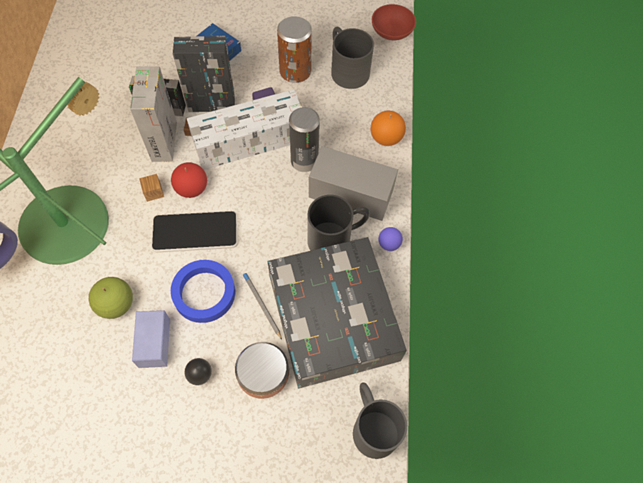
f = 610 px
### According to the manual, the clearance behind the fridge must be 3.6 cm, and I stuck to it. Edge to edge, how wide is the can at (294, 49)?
about 6.3 cm

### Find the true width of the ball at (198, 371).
about 4 cm

